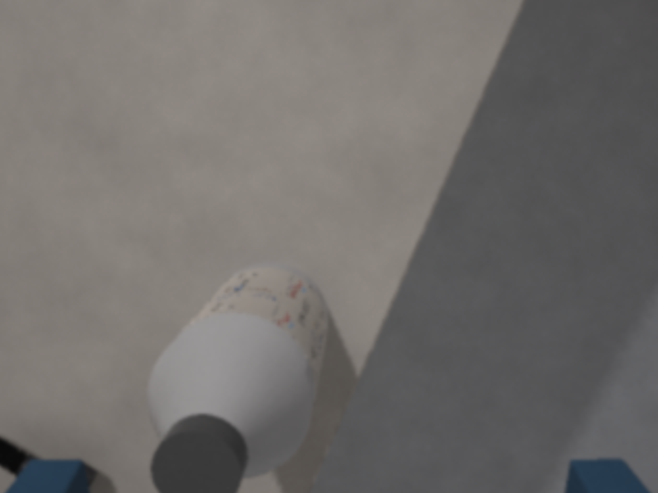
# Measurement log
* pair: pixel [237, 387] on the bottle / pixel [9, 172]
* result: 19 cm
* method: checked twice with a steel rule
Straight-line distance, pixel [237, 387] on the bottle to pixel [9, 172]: 19 cm.
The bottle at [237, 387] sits 20 cm from the camera.
